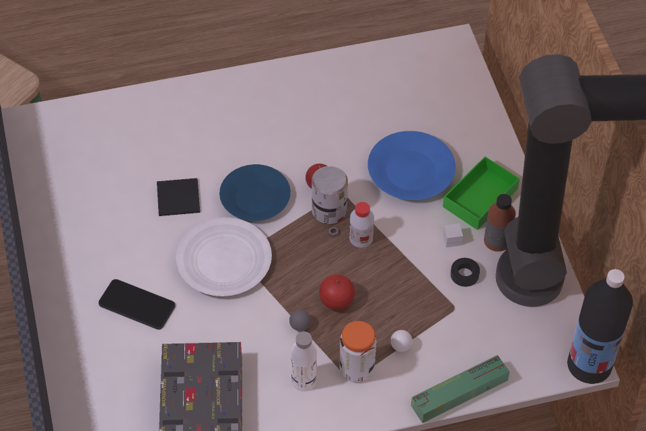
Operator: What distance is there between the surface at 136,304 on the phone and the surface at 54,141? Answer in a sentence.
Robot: The straight-line distance between the surface at 136,304 on the phone and the surface at 54,141 is 1.6ft.
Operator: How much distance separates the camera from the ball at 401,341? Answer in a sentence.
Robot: The range from the camera to the ball at 401,341 is 9.6ft.
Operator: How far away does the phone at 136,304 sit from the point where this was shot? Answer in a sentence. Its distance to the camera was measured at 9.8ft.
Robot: The phone at 136,304 sits 9.8ft from the camera.
